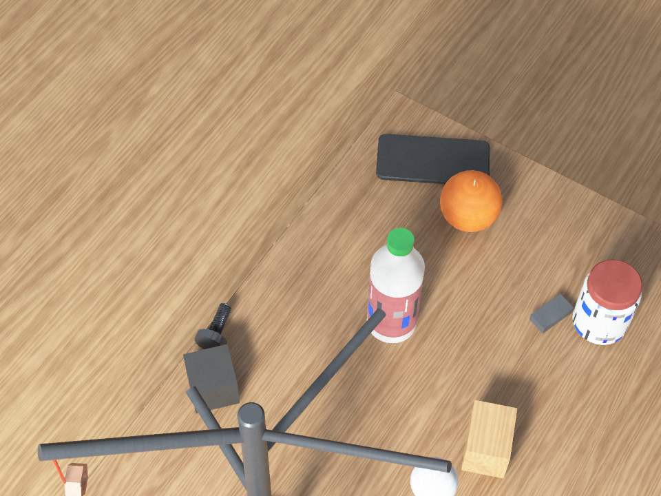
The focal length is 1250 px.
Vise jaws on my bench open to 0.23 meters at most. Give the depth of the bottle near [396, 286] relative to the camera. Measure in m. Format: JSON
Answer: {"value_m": 1.43}
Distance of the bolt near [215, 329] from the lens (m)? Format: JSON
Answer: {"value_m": 1.52}
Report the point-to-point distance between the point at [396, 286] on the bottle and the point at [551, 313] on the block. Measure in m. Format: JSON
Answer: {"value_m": 0.24}
